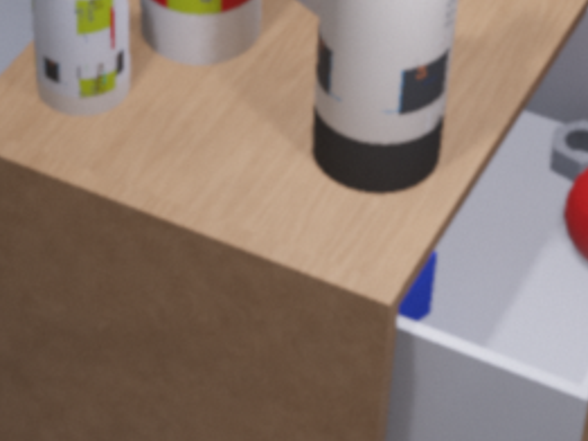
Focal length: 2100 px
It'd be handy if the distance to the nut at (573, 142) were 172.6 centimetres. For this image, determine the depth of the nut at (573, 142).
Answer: roughly 146.4 centimetres
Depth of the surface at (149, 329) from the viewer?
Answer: roughly 127.3 centimetres
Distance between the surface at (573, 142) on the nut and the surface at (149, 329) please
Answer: roughly 35.9 centimetres
